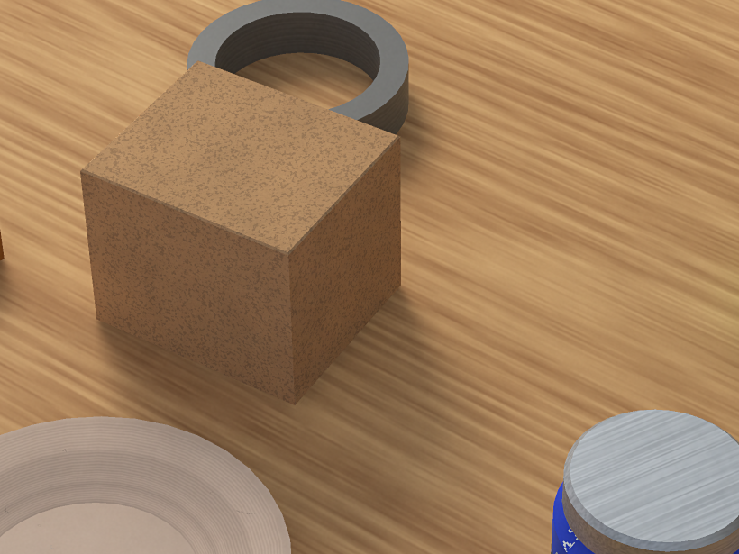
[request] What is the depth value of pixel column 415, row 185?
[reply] 116.1 centimeters
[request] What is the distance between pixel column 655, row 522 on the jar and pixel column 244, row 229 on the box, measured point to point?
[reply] 26.5 centimeters
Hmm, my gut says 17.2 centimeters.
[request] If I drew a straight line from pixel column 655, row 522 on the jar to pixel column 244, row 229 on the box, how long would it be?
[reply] 26.5 centimeters
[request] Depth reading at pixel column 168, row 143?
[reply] 105.3 centimeters
